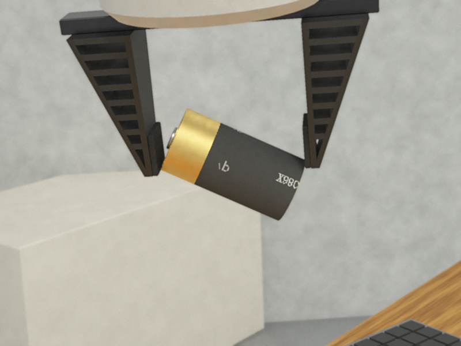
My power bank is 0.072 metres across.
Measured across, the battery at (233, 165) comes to 0.025 metres.
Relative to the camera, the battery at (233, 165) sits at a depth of 0.33 metres.
